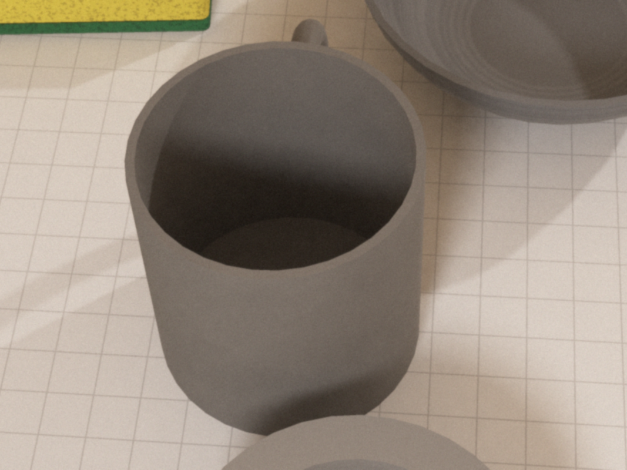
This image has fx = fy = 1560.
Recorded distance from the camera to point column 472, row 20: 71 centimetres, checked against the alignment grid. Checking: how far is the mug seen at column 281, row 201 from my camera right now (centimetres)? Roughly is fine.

64 centimetres

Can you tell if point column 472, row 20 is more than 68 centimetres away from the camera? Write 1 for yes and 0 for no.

1

